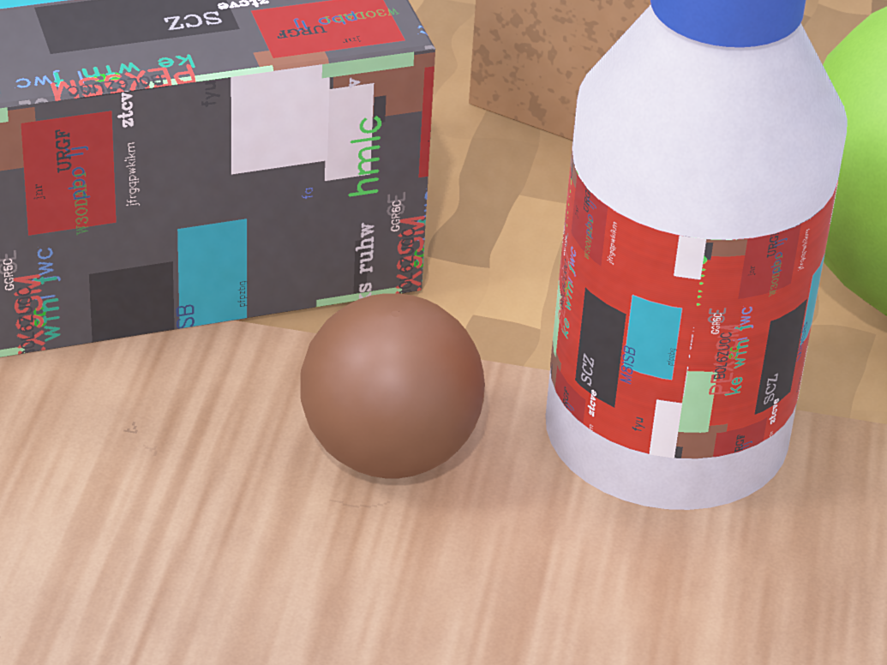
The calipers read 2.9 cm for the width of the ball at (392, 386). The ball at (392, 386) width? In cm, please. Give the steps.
Actual size = 2.9 cm (as stated)
Answer: 2.9 cm
